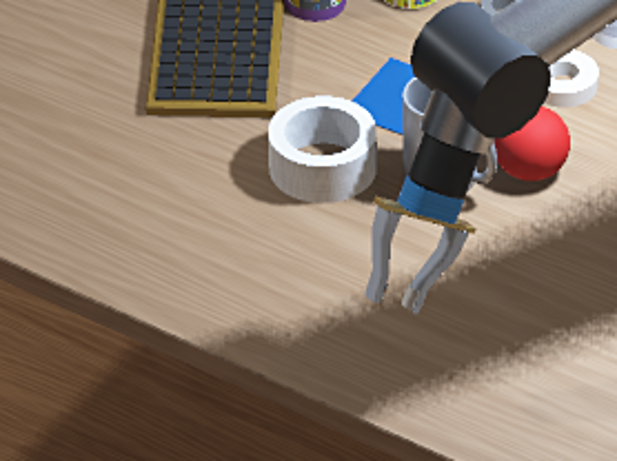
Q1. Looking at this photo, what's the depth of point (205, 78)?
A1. About 4.76 metres

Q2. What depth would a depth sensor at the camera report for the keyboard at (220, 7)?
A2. About 4.85 metres

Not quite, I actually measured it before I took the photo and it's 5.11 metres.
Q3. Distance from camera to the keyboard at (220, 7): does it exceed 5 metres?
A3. Yes

